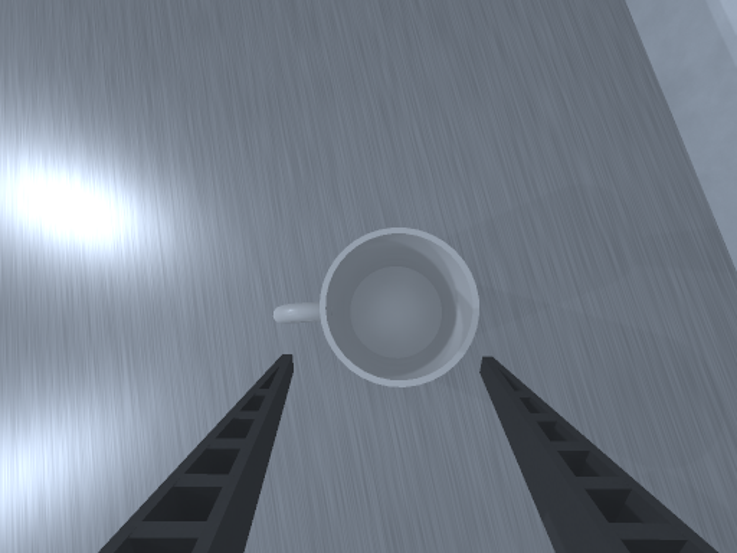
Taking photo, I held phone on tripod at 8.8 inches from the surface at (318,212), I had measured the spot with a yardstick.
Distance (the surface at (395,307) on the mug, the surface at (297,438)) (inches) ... 4.2
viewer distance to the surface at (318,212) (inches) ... 8.8
